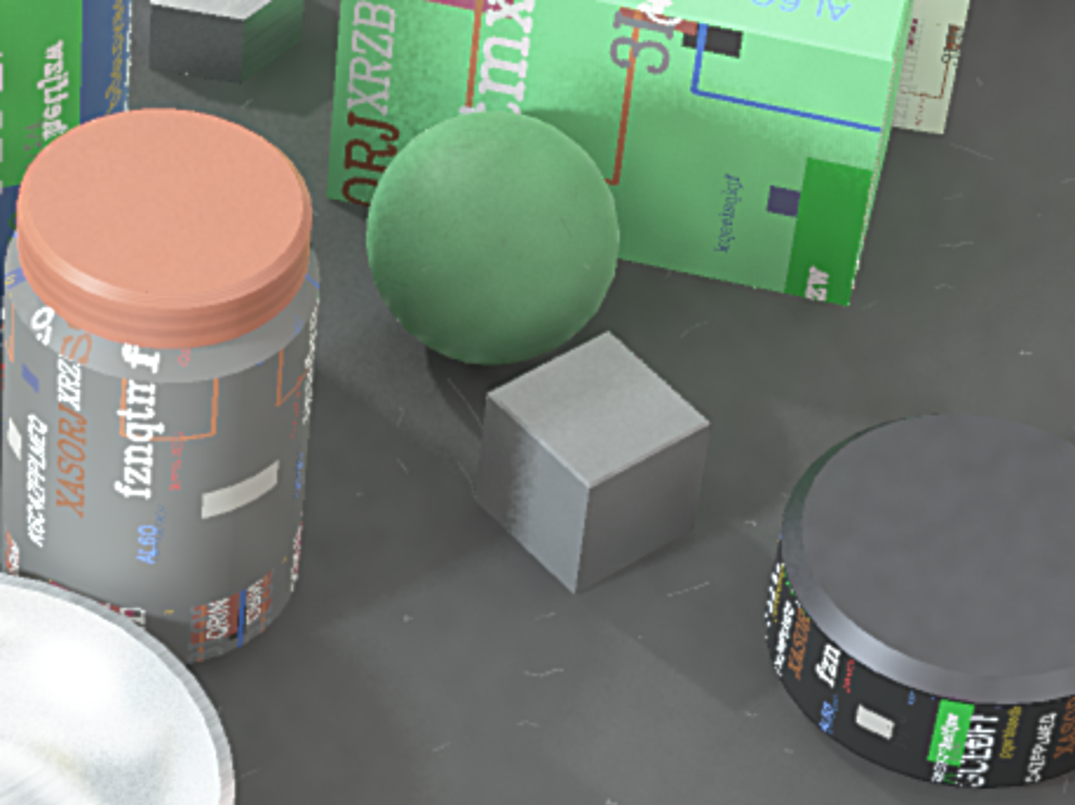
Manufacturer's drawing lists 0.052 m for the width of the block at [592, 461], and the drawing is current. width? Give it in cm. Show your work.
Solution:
True size = 5.2 cm (your figure)
So the width is 5.2 cm.
